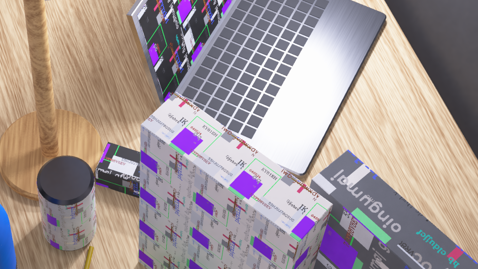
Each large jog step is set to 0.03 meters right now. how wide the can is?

Something like 0.06 meters.

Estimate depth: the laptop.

I'd estimate 1.55 meters.

